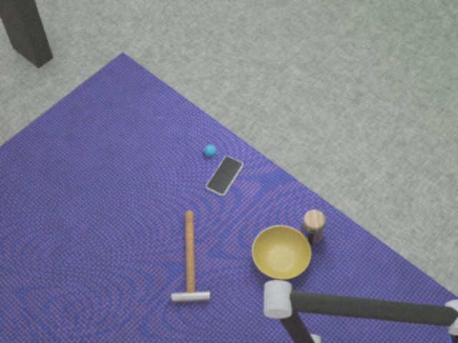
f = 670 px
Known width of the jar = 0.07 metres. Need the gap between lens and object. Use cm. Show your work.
Actual size ~ 7.0 cm (as stated)
Edges: (302, 224), (324, 229)
Size in the image = sqrt((324 - 302)**2 + (229 - 224)**2) = 23 px
Depth = focal length * actual size / size in the image = 670 * 7.0 / 23 = 203.9 cm
